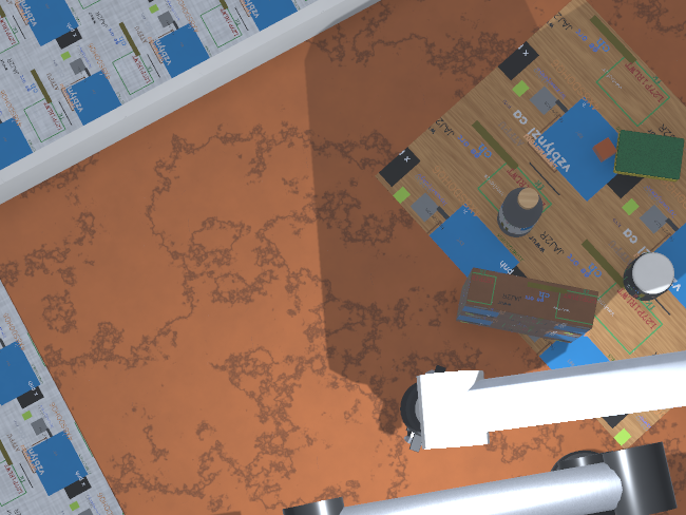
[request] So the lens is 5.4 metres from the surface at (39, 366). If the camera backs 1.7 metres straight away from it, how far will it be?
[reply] That comes to 7.1 metres.
